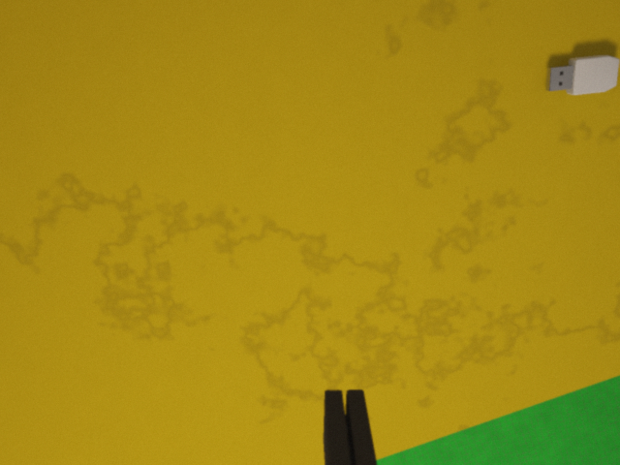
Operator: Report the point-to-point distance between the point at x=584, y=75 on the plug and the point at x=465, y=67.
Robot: Between the point at x=584, y=75 on the plug and the point at x=465, y=67, the distance is 61 millimetres.
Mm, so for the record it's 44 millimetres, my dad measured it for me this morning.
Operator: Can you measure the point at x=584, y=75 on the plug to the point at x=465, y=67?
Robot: The straight-line distance between the point at x=584, y=75 on the plug and the point at x=465, y=67 is 44 millimetres.
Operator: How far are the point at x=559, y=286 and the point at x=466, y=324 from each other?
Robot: The segment joining the point at x=559, y=286 and the point at x=466, y=324 has a length of 45 millimetres.
